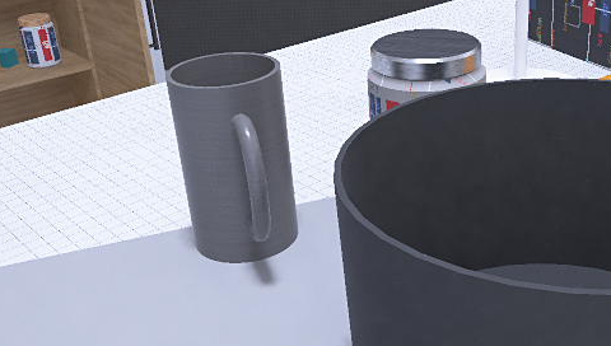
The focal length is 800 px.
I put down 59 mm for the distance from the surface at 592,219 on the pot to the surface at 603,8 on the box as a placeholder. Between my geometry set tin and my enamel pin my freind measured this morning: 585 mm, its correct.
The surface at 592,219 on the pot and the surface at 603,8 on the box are 380 mm apart.
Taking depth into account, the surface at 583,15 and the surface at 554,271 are 411 mm apart.
